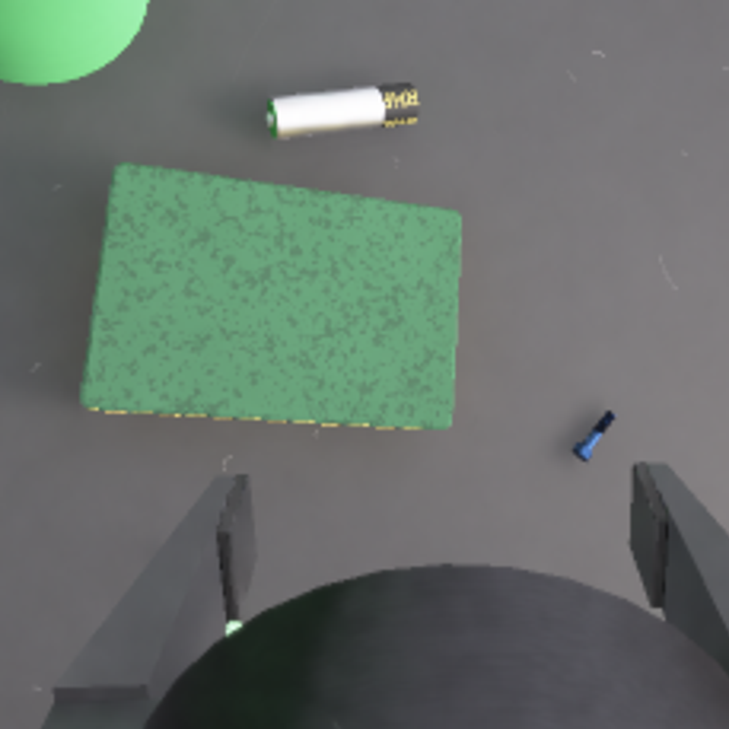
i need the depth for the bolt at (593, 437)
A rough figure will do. Seen from the camera, the bolt at (593, 437) lies at a depth of 32 centimetres.
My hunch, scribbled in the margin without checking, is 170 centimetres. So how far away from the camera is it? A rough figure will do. The camera sees the bolt at (593, 437) at a depth of 32 centimetres.
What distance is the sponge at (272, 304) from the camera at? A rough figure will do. The z-distance from the camera to the sponge at (272, 304) is 27 centimetres.
